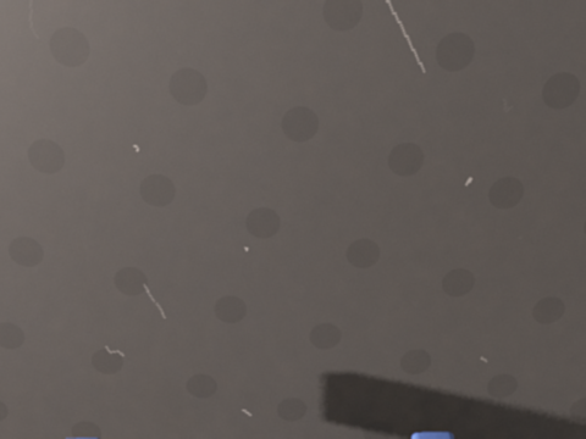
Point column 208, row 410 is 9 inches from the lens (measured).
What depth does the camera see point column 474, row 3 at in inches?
It's 6.8 inches away.
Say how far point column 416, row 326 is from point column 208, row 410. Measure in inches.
It comes to 3 inches.
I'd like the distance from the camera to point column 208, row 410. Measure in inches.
That's given as 9 inches.
